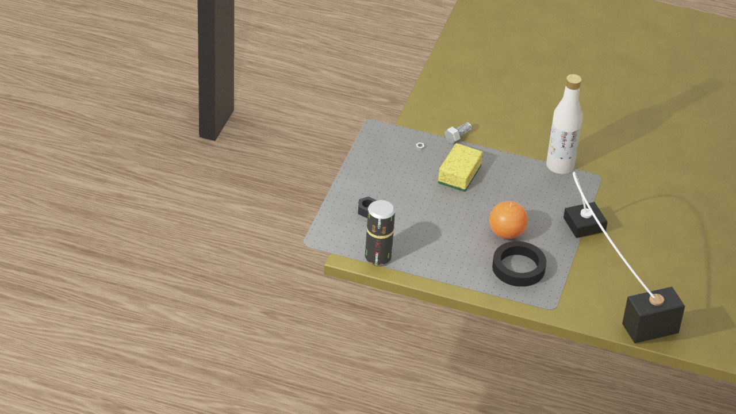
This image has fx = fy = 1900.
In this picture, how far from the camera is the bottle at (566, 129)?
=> 3.91 meters.
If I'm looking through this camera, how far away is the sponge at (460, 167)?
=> 3.93 meters.
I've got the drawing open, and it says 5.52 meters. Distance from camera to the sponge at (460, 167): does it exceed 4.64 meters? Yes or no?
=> Yes.
